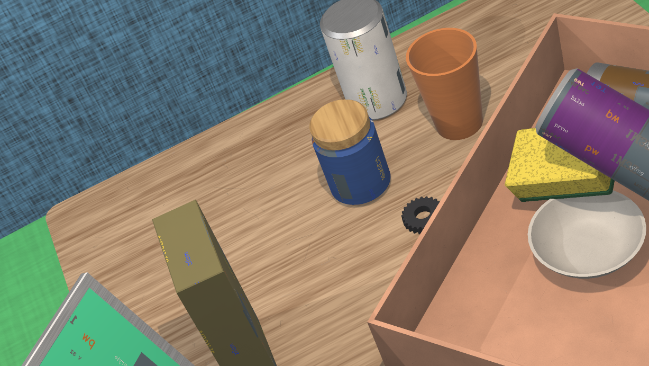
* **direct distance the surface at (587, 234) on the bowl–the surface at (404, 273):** 0.181 meters.
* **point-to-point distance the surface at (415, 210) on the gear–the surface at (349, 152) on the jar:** 0.088 meters.
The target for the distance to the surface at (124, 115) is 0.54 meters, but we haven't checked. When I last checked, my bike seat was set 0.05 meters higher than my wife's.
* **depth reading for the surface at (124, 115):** 1.488 meters.
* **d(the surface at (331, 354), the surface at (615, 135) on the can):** 0.315 meters.
